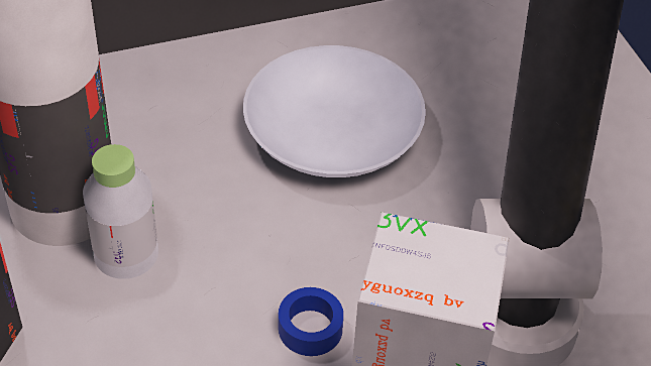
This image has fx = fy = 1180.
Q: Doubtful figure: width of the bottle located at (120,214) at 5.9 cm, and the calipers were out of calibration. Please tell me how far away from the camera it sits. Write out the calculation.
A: Physical size ≈ 4.7 cm
Edge pixels: (87, 216), (152, 206)
Apparent size = √((152 − 87)² + (216 − 206)²) = 66 px
Distance from the camera = focal length × physical size ÷ apparent size = 1180 × 4.7 ÷ 66 = 84.0 cm
